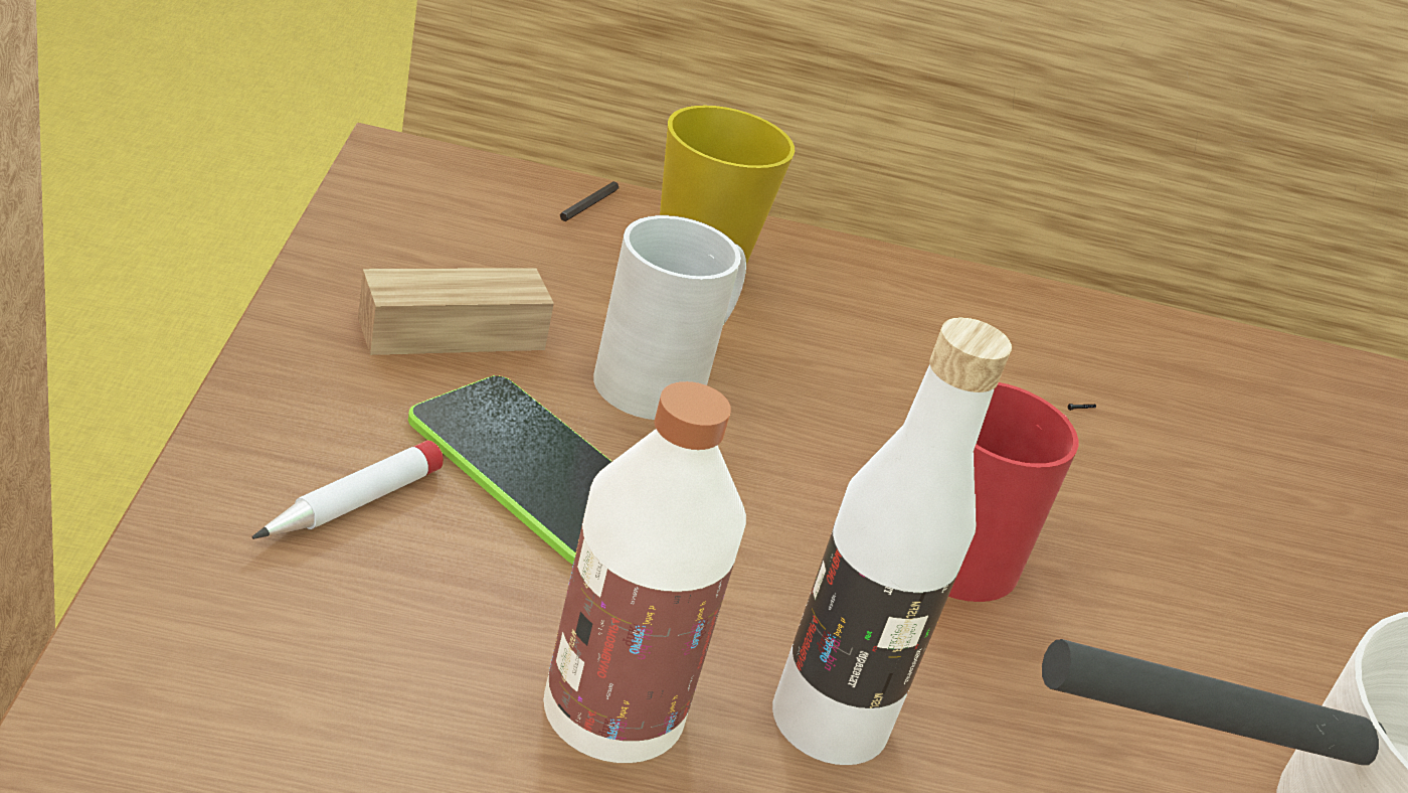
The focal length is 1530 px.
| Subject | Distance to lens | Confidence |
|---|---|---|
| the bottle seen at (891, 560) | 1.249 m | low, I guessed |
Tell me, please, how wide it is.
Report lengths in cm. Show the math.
Distance from the camera ≈ 68.1 cm
Edges: (837, 517), (962, 563)
Apparent size = √((962 - 837)² + (563 - 517)²) = 133 px
Actual size = distance from the camera · apparent size / focal length = 68.1 · 133 / 1530 = 5.9 cm
